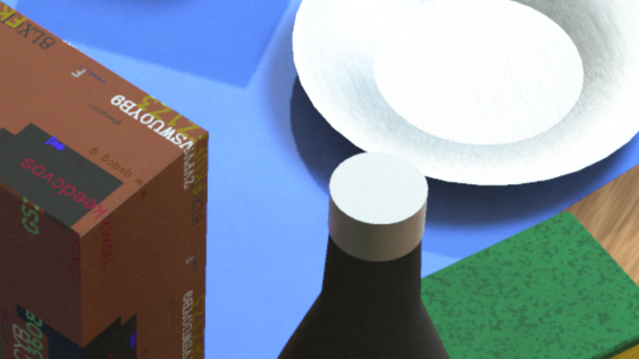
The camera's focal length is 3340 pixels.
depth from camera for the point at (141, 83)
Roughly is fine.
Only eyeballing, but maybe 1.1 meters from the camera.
about 1.4 meters
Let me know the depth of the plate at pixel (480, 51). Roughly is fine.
about 1.4 meters
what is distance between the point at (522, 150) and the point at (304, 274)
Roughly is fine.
about 0.1 meters
